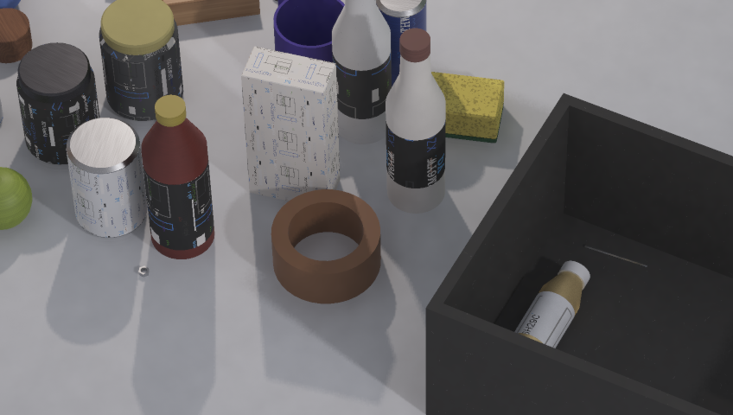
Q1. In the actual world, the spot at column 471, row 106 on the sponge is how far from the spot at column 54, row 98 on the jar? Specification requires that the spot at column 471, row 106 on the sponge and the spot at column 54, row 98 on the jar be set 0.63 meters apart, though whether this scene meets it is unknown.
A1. 0.43 meters

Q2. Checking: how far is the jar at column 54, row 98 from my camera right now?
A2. 3.11 meters

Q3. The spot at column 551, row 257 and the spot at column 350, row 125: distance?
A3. 0.26 meters

